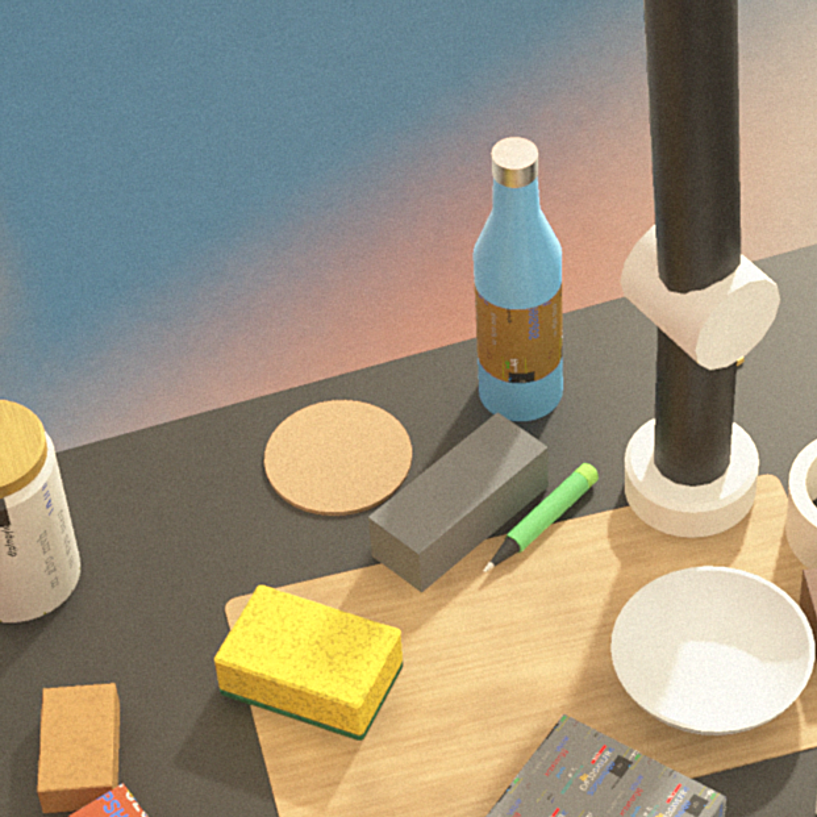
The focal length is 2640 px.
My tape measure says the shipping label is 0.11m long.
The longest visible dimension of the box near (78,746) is 0.08m.
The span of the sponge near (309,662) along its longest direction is 0.11m.
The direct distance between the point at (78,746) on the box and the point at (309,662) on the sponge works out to 0.15m.
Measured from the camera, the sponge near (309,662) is 1.68m away.
